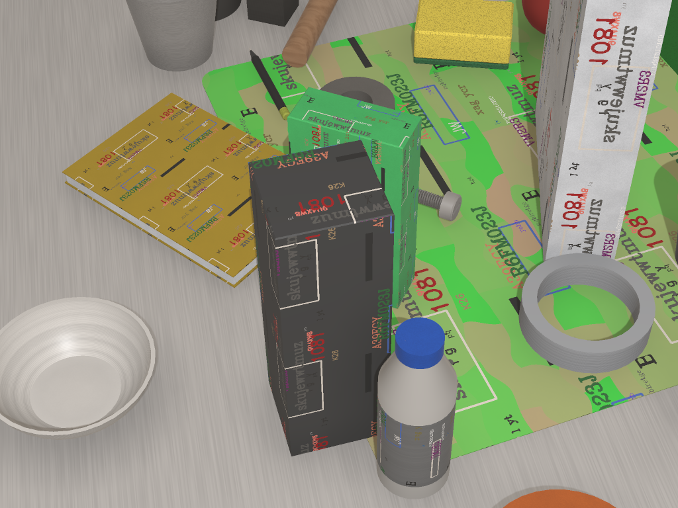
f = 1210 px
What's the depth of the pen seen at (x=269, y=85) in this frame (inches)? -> 43.8 inches
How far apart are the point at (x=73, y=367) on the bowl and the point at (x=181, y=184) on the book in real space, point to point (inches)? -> 7.7 inches
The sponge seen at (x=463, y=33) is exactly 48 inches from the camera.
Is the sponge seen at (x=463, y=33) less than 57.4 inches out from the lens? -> yes
